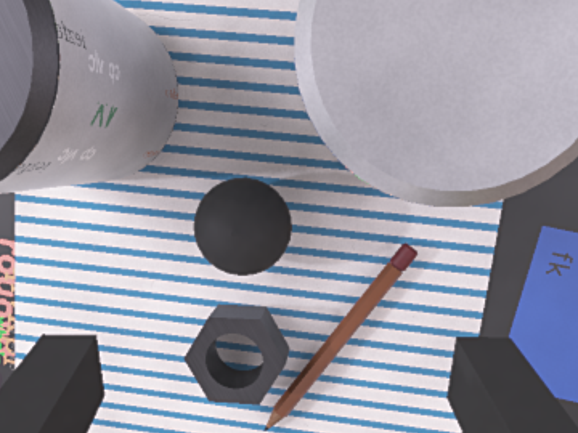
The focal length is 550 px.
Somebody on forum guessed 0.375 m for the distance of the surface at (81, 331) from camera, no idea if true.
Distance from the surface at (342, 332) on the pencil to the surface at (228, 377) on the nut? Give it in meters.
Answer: Somewhere around 0.055 m.
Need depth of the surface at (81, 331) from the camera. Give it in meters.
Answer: I'd estimate 0.255 m.
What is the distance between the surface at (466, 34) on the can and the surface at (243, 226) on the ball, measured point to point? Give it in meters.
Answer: Approximately 0.107 m.
